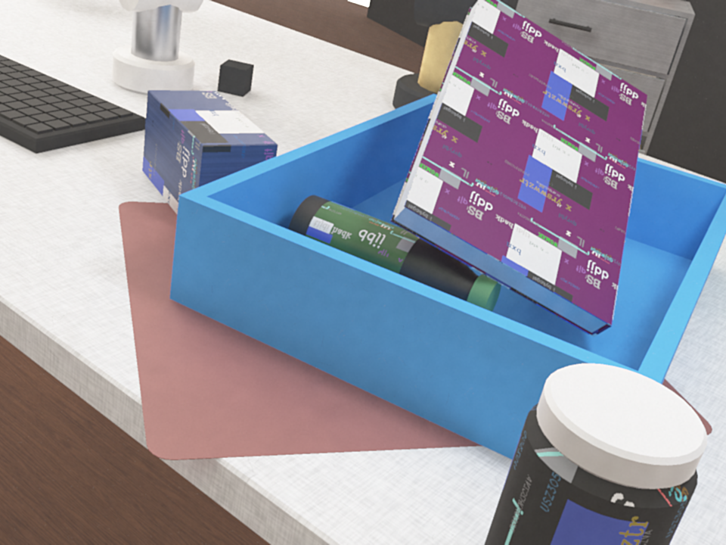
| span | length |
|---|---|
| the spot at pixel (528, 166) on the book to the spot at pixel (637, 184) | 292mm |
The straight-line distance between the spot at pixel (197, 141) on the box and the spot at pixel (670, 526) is 585mm.
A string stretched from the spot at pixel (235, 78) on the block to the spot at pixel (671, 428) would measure 1041mm.
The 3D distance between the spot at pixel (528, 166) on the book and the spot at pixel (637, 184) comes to 292mm.
